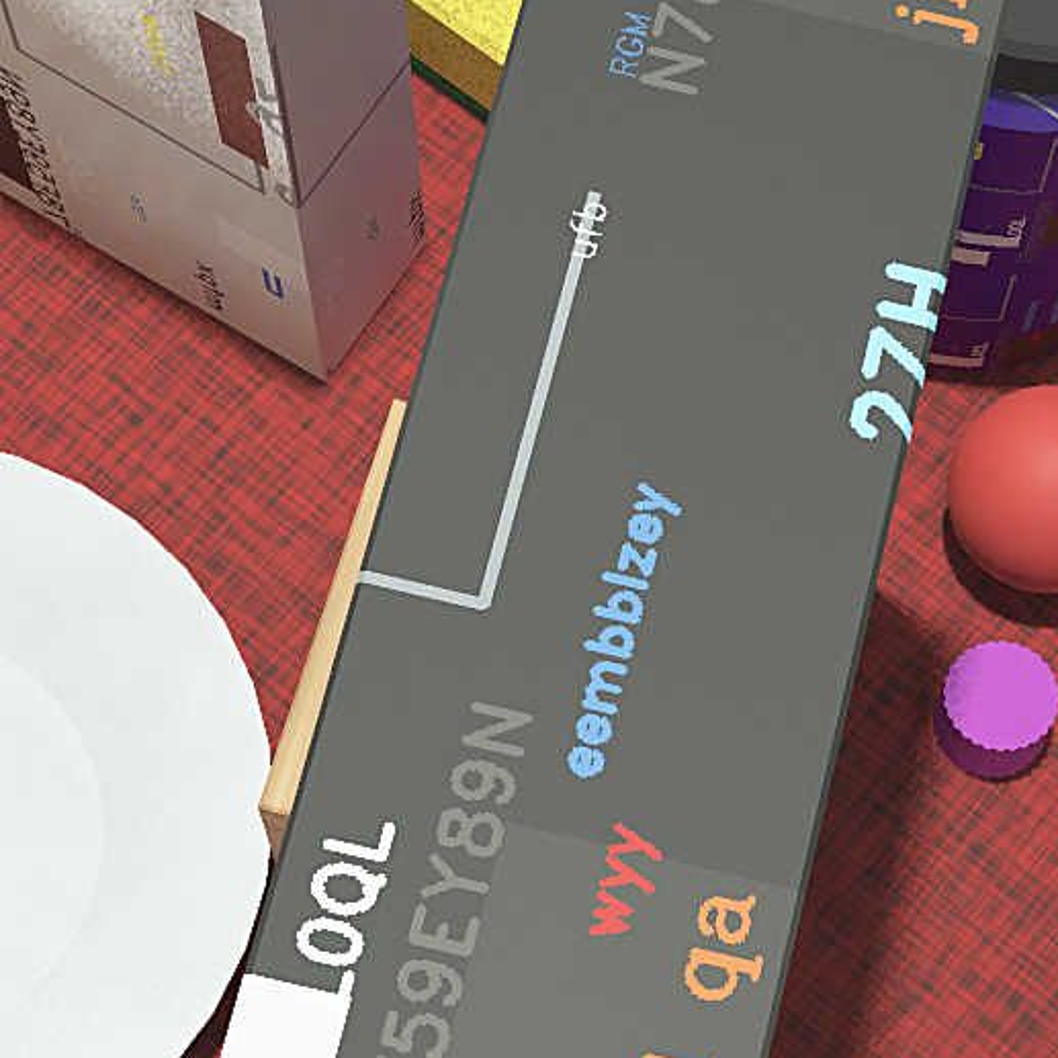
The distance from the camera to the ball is 58.6 cm.
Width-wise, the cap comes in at 2.3 cm.
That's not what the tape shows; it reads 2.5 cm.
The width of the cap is 2.5 cm.
